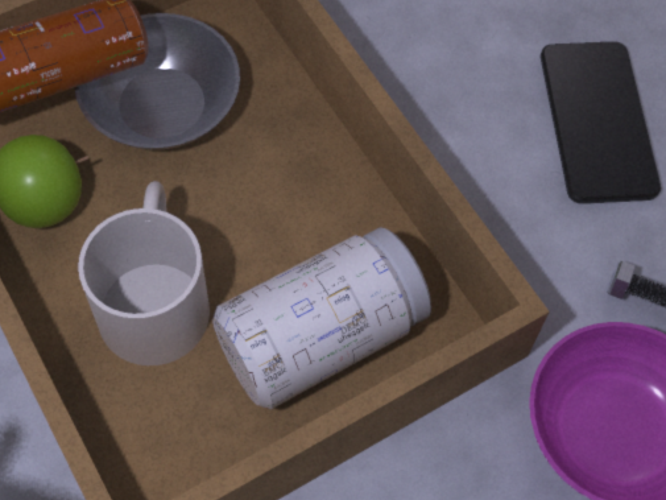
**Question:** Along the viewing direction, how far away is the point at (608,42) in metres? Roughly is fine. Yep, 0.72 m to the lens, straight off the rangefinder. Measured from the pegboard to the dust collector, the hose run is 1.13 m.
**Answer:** 0.72 m

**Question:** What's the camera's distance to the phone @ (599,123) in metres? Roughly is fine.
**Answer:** 0.69 m

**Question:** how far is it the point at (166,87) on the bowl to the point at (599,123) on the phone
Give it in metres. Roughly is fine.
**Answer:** 0.26 m

